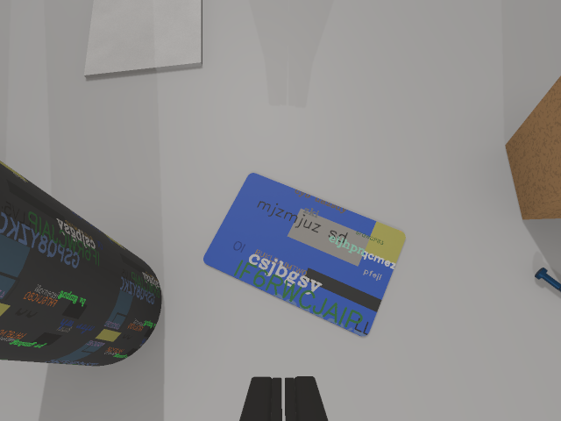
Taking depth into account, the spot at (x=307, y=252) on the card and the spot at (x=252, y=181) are 2 inches apart.
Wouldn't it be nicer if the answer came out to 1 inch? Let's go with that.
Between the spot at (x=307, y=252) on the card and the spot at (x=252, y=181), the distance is 2 inches.
